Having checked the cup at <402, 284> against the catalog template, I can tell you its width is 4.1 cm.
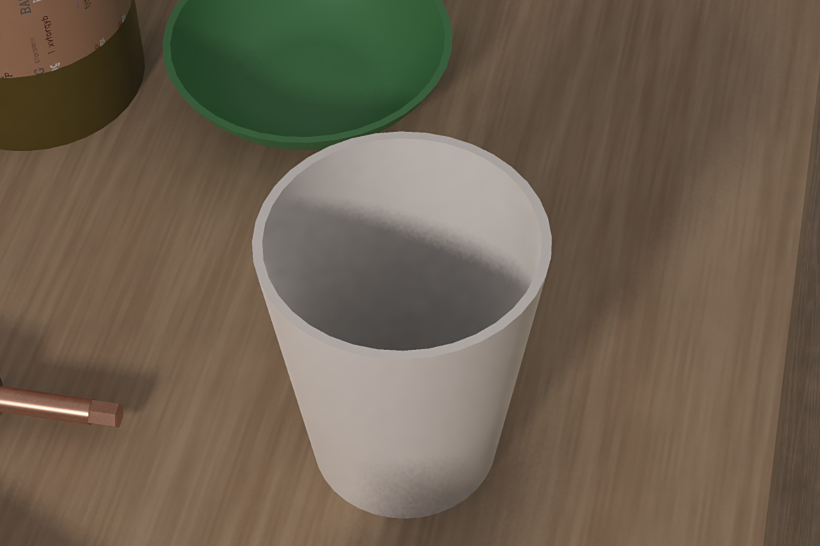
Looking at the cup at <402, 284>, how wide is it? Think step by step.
Real size ~ 4.1 cm (given)
Answer: 4.1 cm
